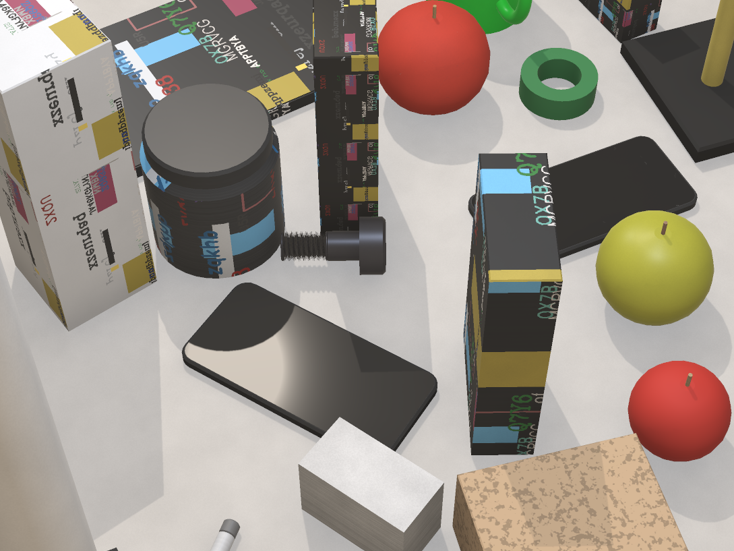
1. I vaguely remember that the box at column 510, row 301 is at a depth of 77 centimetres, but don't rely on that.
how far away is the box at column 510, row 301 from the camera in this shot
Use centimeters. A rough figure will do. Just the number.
73
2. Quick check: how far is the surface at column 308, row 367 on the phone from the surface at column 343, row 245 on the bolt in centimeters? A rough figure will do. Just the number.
9
